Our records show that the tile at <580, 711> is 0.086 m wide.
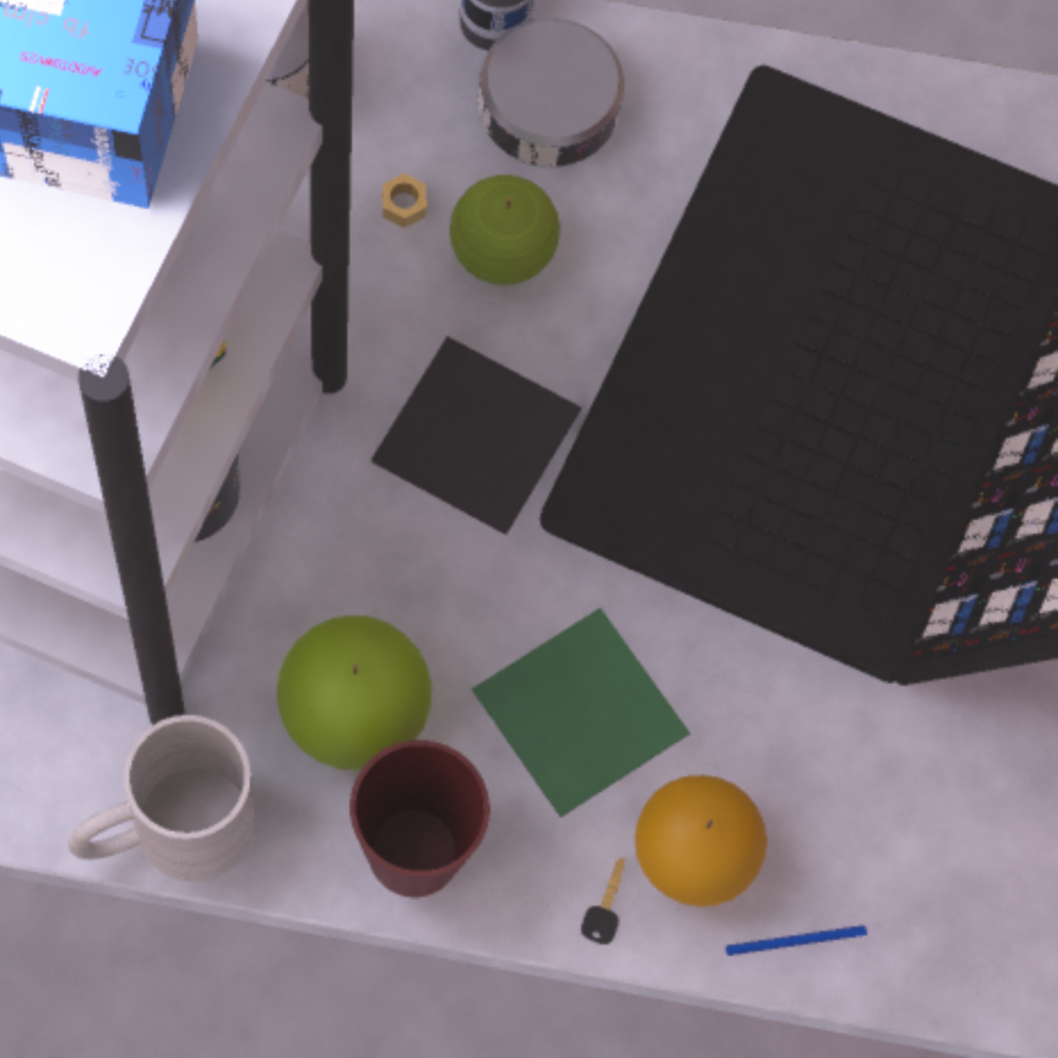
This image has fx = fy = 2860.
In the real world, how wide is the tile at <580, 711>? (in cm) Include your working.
Real span ~ 8.6 cm (as stated)
There's nothing to calculate: the width is 8.6 cm.
